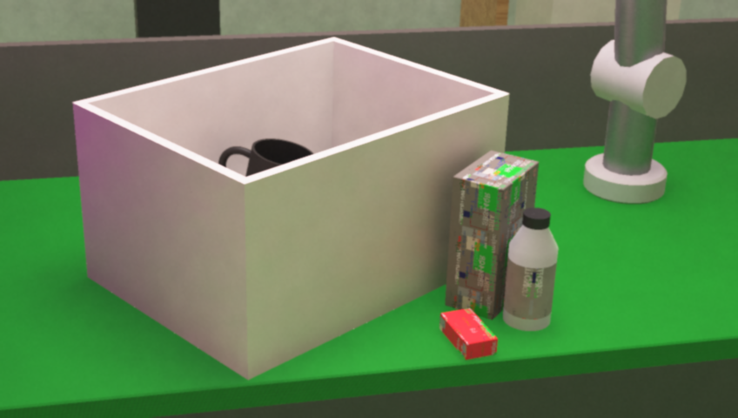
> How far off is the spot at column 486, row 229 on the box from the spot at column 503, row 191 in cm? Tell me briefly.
Around 5.3 centimetres.
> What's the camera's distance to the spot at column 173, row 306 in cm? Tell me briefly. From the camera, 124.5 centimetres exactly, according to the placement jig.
It's 124.5 centimetres away.
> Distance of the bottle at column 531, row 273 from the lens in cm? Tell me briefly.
The depth is 125.4 centimetres.
